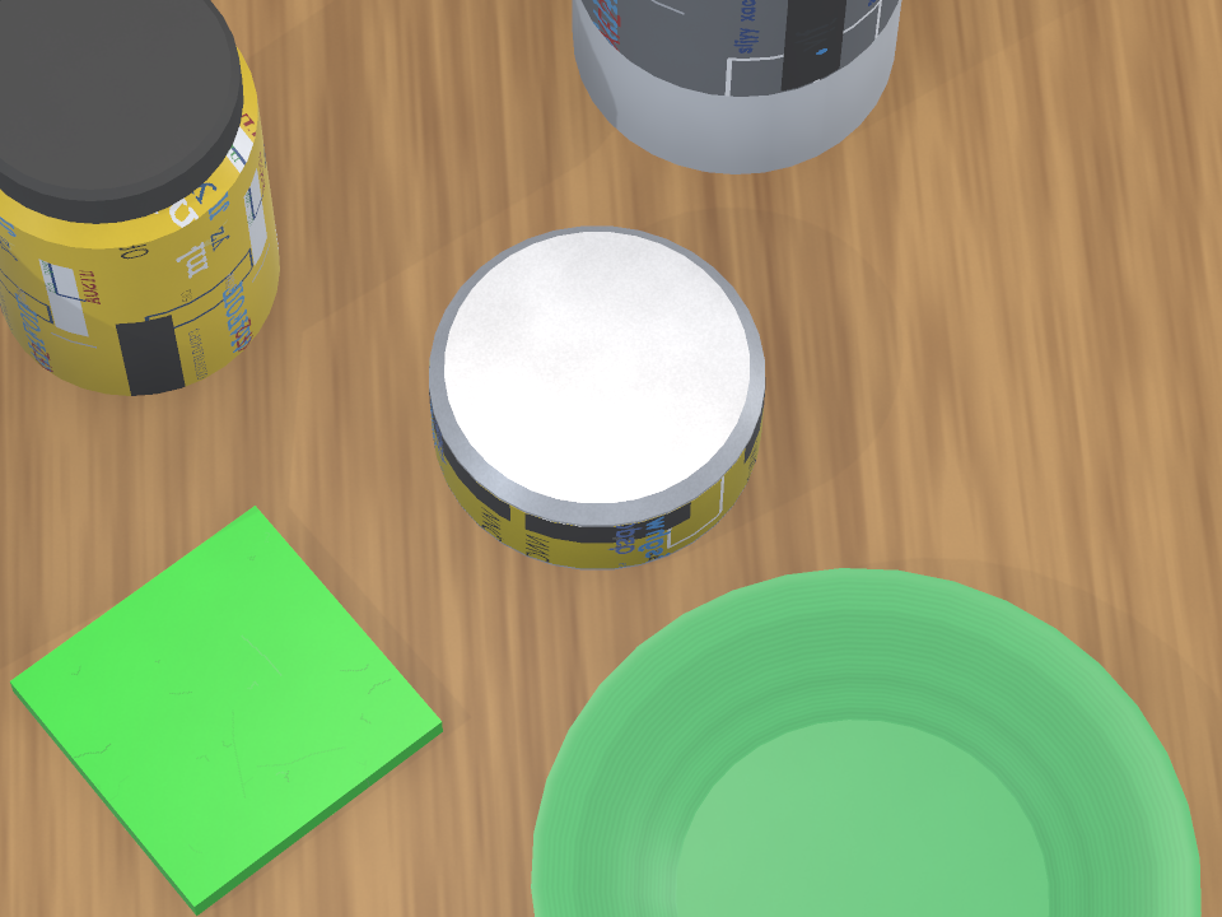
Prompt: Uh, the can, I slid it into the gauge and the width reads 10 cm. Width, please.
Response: 10 cm.

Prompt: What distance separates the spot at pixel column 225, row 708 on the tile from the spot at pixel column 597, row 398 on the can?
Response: About 14 cm.

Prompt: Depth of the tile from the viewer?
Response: About 120 cm.

